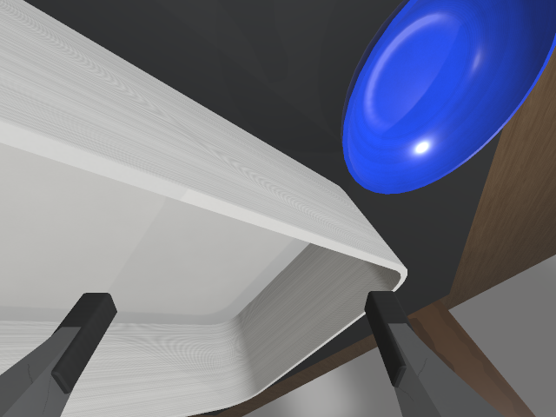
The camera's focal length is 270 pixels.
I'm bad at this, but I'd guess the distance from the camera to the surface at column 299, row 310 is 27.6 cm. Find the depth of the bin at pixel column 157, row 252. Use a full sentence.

The distance from the camera to the bin at pixel column 157, row 252 is 19.9 cm.

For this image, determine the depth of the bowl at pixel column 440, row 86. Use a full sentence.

Along the camera's viewing axis, the bowl at pixel column 440, row 86 is 18.3 cm out.

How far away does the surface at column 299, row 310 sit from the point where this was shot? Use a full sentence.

Seen from the camera, the surface at column 299, row 310 lies at a depth of 24.3 cm.

